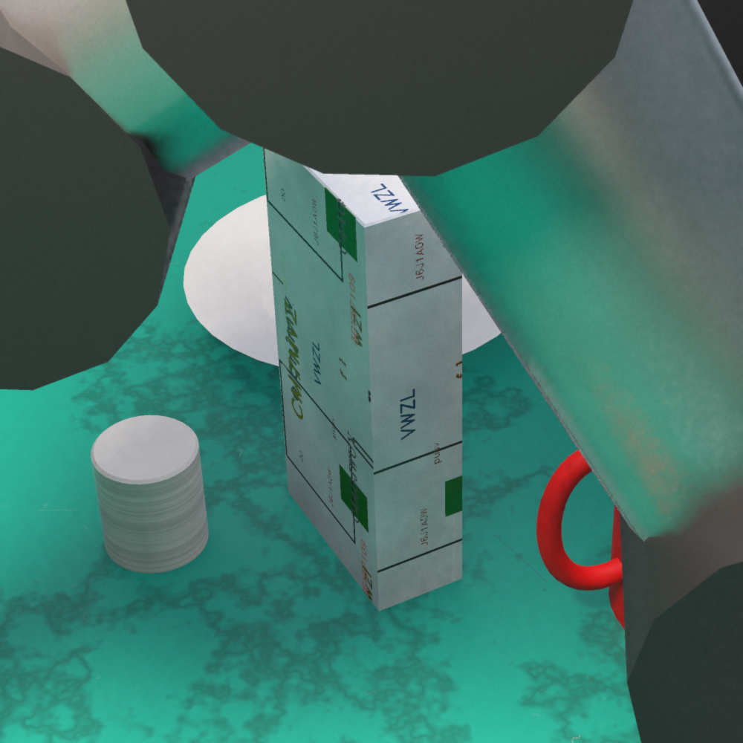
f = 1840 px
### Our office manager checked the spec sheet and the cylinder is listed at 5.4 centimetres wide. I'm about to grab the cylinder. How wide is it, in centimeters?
5.4 centimetres wide.

